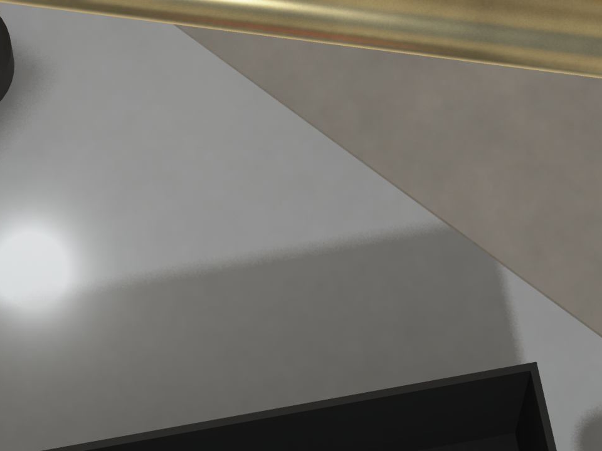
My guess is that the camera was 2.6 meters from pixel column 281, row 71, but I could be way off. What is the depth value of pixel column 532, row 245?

2.6 meters.

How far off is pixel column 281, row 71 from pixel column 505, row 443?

0.84 meters.

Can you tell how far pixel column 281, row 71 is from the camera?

2.65 meters.

